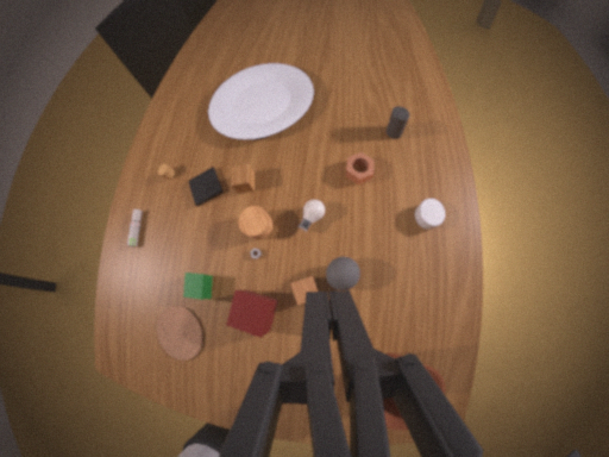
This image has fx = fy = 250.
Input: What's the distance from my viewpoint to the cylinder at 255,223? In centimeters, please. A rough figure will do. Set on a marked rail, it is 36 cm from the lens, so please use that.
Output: 36
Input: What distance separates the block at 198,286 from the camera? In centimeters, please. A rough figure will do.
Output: 34
